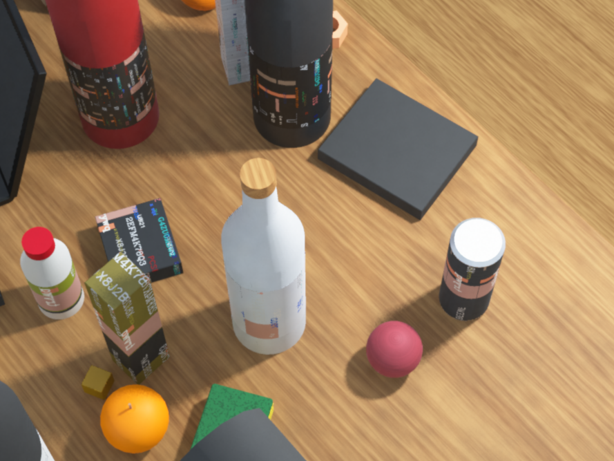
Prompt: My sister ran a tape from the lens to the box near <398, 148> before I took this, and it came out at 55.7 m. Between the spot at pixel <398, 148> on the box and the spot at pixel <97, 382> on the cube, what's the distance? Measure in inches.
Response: 16.1 inches

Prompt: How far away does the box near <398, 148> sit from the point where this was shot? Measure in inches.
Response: About 55.7 inches, going by the photo. Is 55.7 m a typo?

